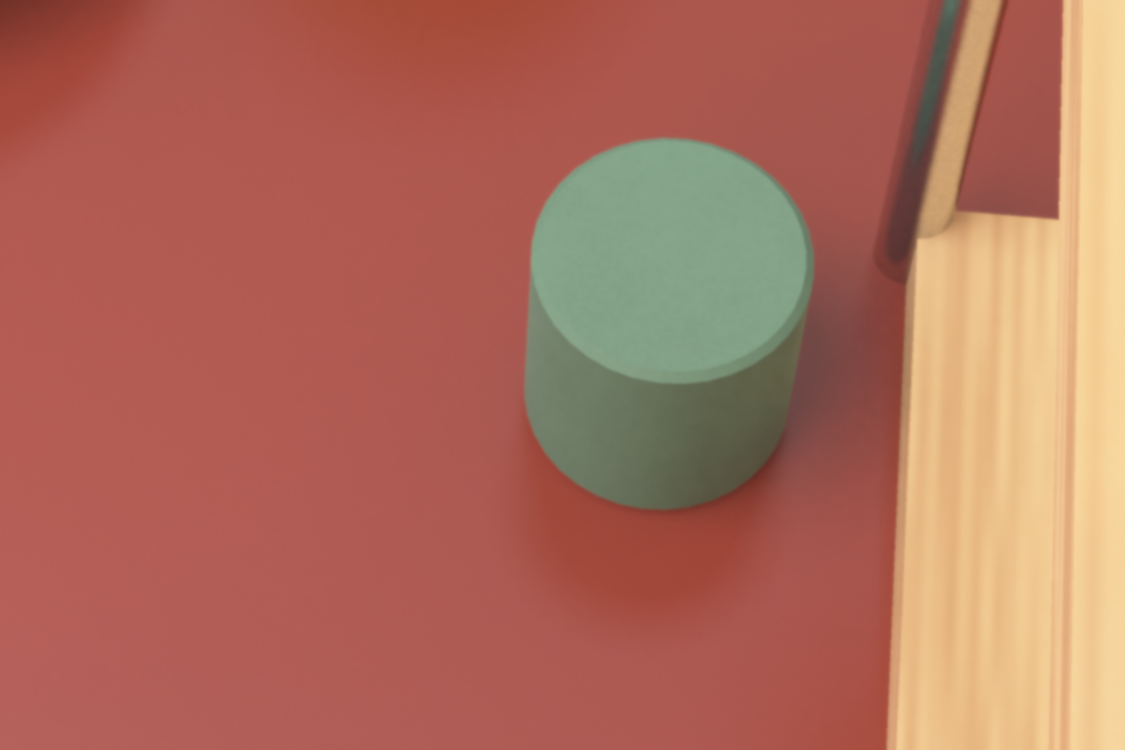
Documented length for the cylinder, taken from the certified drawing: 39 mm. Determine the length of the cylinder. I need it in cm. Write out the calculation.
Real size ≈ 3.9 cm (your figure)
No estimate is needed, so the answer is 3.9 cm.
